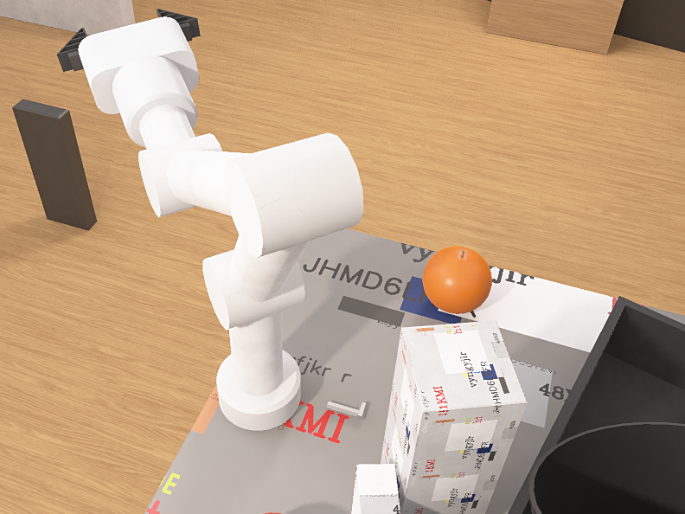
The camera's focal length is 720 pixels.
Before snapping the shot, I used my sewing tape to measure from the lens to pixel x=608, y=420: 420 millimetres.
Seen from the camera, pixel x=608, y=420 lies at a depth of 420 millimetres.
